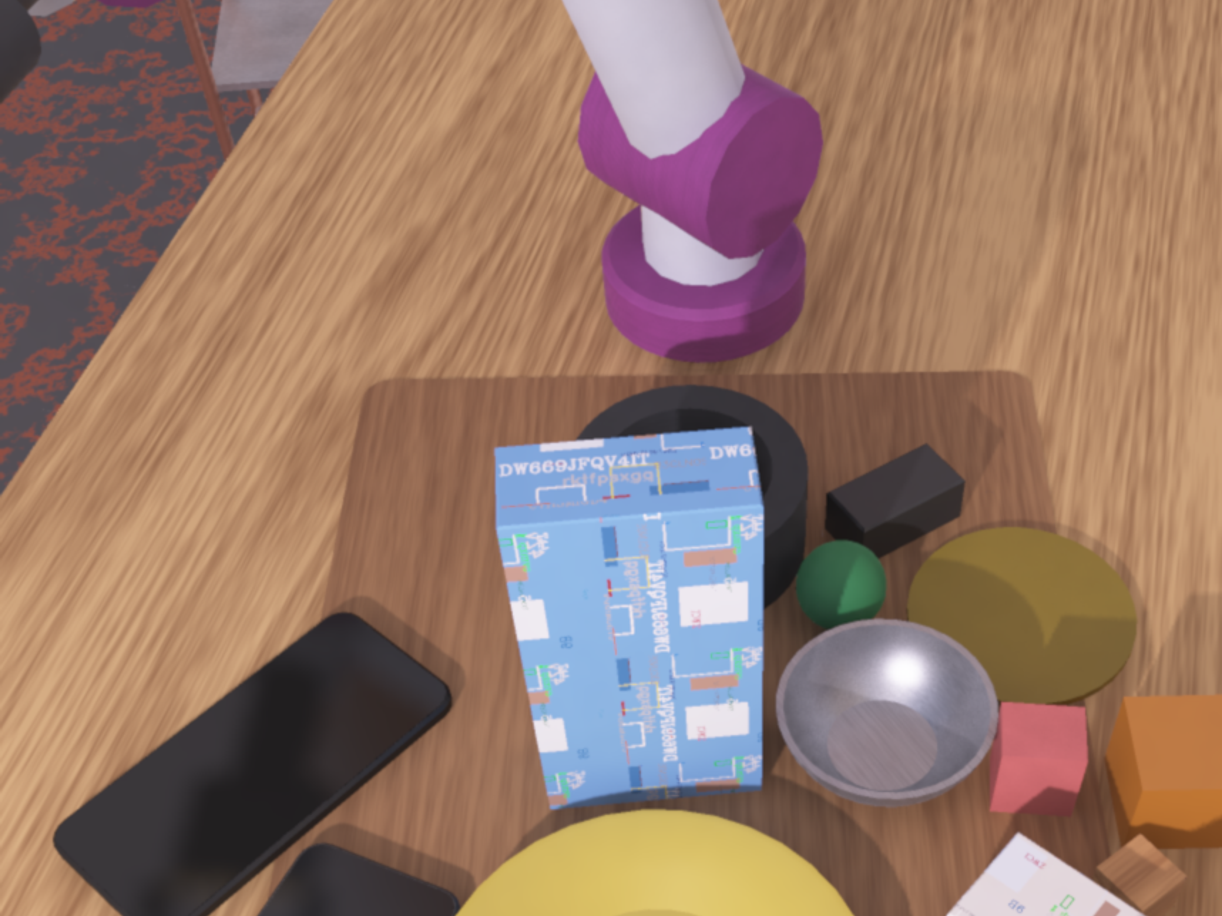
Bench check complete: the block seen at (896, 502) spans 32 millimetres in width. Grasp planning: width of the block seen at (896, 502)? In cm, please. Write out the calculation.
Actual size ≈ 3.2 cm, as given
So the width is 3.2 cm.
